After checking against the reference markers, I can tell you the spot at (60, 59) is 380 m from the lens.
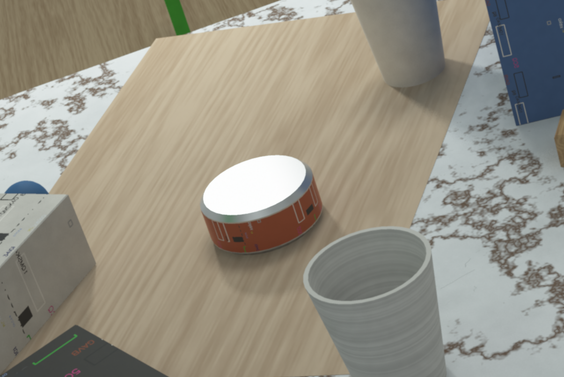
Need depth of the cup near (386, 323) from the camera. Its depth is about 98.2 cm.
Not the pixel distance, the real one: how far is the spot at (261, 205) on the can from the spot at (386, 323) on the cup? That's roughly 24.5 cm.
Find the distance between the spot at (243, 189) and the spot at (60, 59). Roughly 264.4 cm.
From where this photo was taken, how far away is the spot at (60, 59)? That 380 m doesn't fit this picture. I'd estimate 382 cm.
